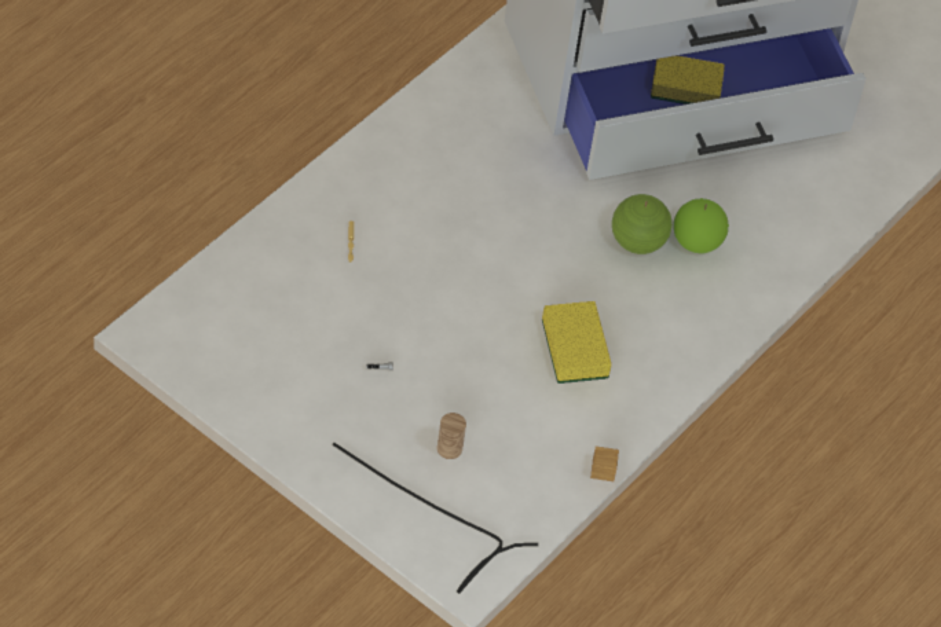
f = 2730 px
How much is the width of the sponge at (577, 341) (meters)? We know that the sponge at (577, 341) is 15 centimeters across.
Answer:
For the sponge at (577, 341), the width is 0.15 meters.
